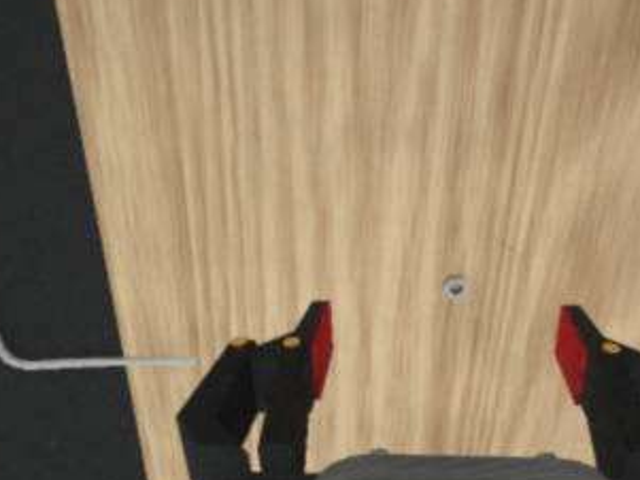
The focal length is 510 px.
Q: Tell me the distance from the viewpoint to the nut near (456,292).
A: 29 cm
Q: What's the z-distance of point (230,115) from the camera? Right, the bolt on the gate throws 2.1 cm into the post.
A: 26.8 cm
